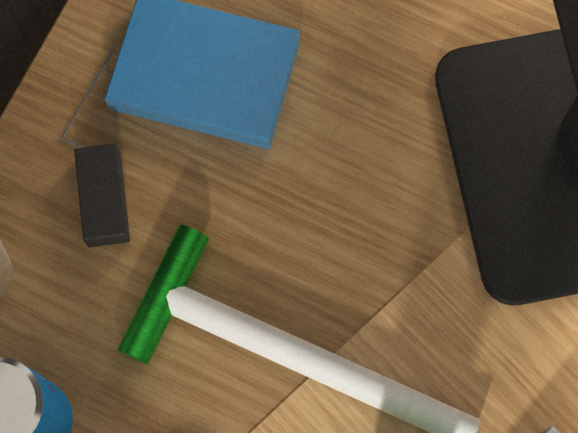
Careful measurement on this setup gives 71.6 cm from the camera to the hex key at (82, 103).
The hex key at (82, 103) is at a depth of 71.6 cm.
